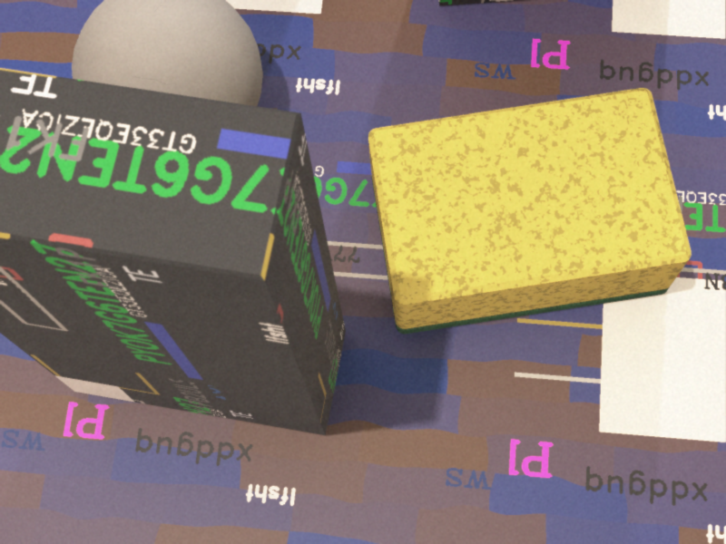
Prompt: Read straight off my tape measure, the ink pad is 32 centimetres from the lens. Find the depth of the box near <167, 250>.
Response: 24 centimetres

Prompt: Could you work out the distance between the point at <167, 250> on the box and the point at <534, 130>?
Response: 19 centimetres

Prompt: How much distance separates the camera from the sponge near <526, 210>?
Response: 39 centimetres

